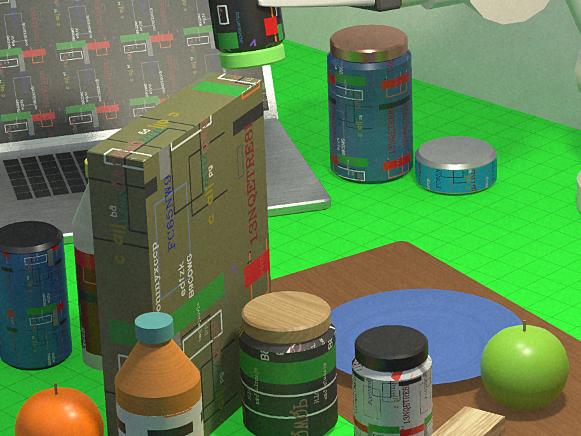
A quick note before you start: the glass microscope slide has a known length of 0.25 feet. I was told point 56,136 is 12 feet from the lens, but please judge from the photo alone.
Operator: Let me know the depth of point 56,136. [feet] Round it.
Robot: 9 feet
